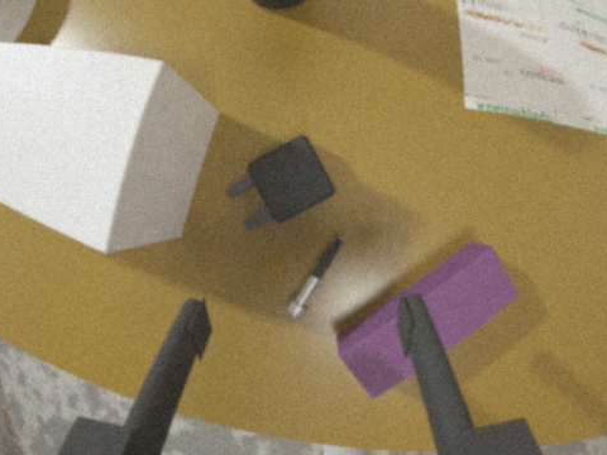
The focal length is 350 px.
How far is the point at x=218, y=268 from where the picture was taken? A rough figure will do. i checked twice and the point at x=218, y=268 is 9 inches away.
Seen from the camera, the point at x=218, y=268 lies at a depth of 9 inches.

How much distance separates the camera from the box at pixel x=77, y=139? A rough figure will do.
Measured from the camera, the box at pixel x=77, y=139 is 5 inches away.

